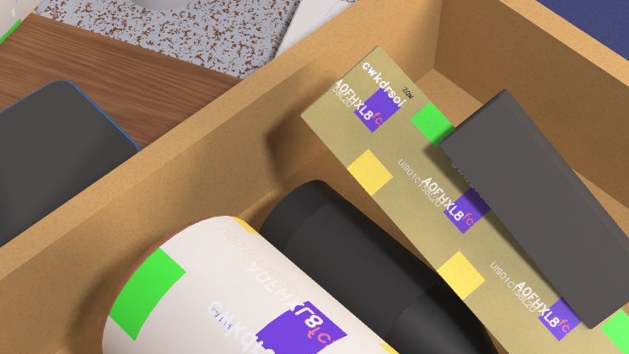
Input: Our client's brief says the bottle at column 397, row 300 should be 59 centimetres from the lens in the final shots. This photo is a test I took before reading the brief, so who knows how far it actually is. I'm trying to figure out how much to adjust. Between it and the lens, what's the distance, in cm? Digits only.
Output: 50.5
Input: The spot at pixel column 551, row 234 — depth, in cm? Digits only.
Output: 46.2
